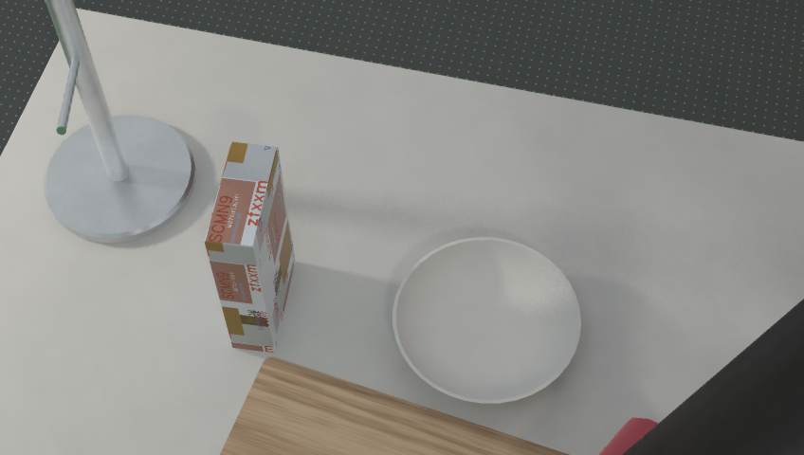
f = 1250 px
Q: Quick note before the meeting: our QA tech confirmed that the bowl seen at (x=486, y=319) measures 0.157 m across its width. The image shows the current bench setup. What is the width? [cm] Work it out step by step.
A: Actual size = 15.7 cm (given)
No estimate is needed, so the answer is 15.7 cm.
